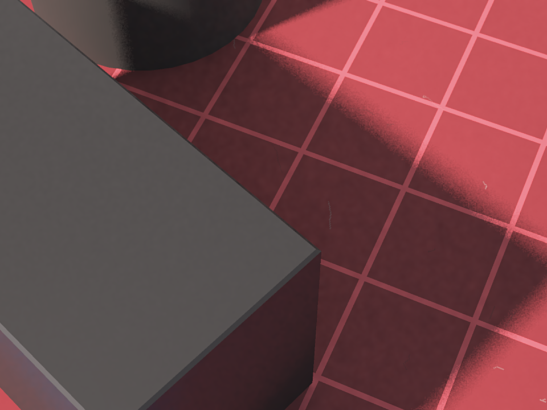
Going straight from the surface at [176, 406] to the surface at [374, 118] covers 5.4 inches.
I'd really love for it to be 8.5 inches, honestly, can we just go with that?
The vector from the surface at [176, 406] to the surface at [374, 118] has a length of 5.4 inches.
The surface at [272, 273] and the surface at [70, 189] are 1.8 inches apart.
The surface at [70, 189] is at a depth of 9 inches.
